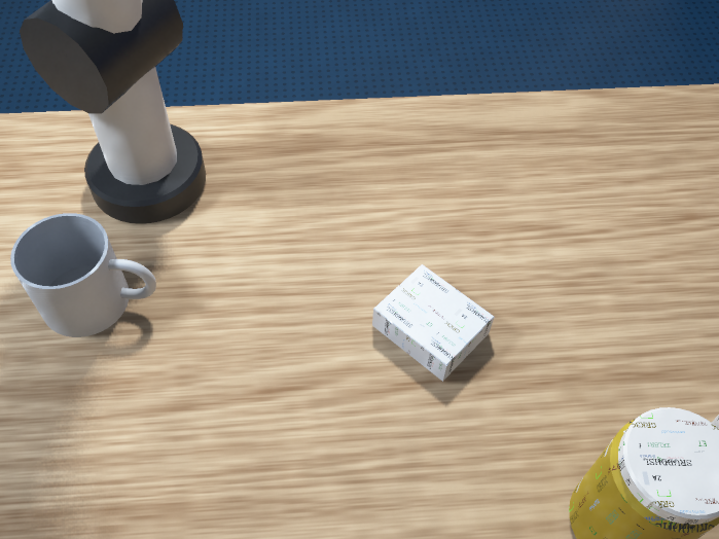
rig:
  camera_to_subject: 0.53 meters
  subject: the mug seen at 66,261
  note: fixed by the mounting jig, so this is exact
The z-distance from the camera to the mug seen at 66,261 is 0.53 meters.
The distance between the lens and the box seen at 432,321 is 0.5 meters.
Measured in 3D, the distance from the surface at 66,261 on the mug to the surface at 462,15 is 1.17 meters.
